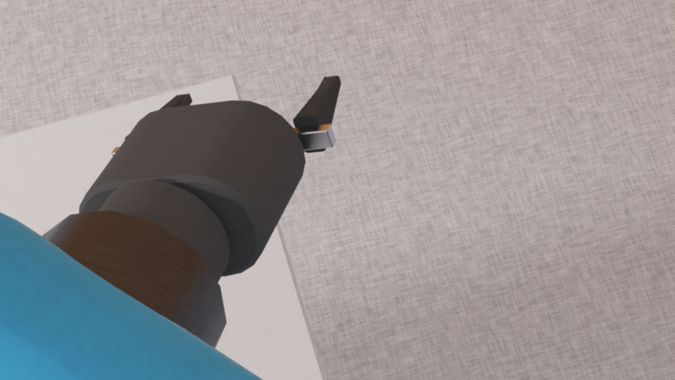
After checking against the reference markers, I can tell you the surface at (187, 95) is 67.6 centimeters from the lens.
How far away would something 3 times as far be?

202.8 centimeters.

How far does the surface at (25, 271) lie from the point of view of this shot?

46.7 centimeters.

